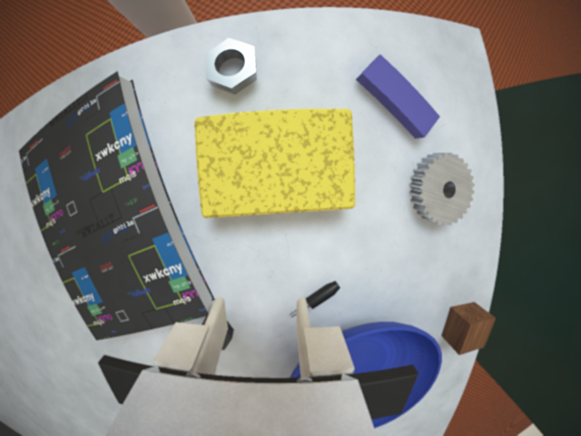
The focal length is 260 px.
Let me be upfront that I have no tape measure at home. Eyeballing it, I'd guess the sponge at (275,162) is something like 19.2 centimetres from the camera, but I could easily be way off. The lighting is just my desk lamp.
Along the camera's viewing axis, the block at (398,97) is 15.6 centimetres out.
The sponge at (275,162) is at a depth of 14.6 centimetres.
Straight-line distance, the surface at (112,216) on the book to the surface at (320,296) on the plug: 16.1 centimetres.
